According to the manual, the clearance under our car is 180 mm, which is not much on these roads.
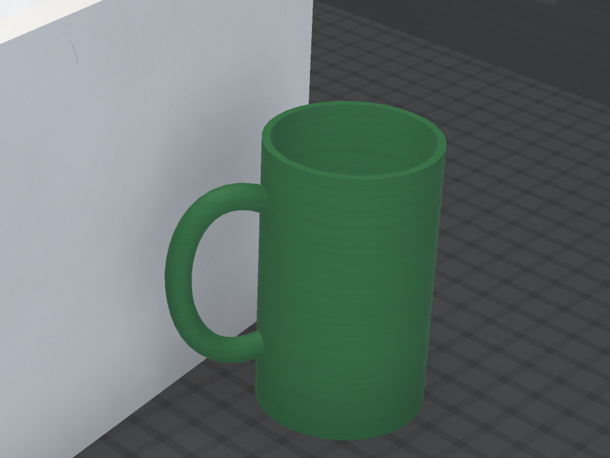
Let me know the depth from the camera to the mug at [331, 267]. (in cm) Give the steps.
Actual span ≈ 9.9 cm
Edges: (167, 254), (434, 278)
Span in the image = √((434 − 167)² + (278 − 254)²) = 268 px
Focal length ≈ 1580 px
Distance = focal length × actual span / span in the image = 1580 × 9.9 / 268 = 58.4 cm
